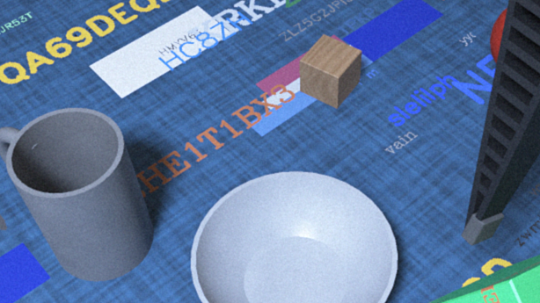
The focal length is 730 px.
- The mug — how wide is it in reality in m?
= 0.061
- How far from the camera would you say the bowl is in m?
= 0.472
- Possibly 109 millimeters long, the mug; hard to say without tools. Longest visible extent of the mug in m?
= 0.11
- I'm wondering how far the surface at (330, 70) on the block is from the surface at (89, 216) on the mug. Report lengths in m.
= 0.21
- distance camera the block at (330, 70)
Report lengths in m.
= 0.528
